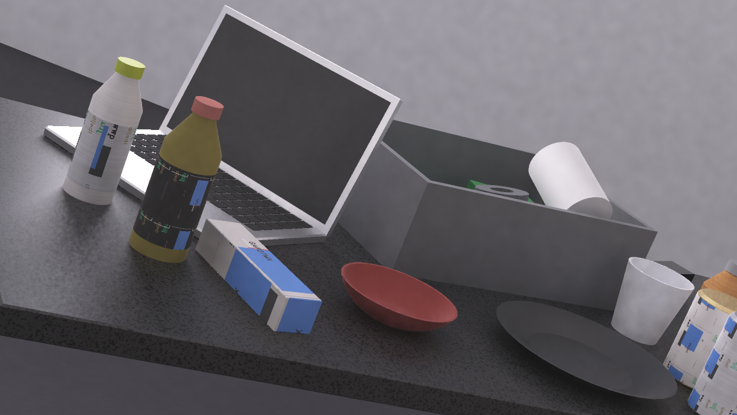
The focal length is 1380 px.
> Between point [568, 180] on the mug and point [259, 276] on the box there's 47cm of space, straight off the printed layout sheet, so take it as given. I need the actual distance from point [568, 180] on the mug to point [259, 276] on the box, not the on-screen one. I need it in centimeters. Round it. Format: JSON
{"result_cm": 47}
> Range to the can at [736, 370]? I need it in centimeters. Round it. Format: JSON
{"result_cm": 127}
